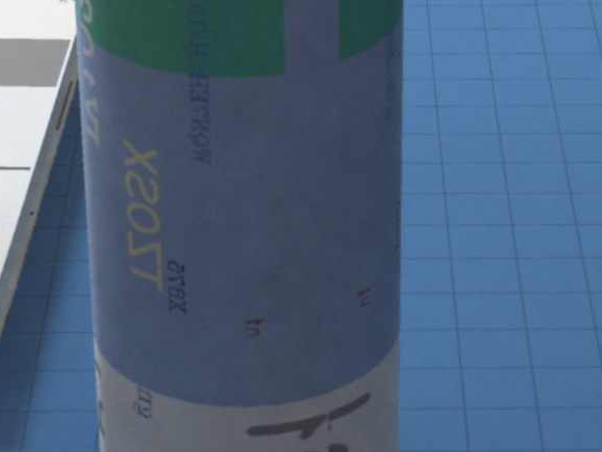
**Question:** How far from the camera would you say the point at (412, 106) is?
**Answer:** 581 mm

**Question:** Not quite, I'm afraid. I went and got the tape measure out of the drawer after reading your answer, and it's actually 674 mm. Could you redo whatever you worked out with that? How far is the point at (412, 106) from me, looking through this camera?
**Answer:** 674 mm

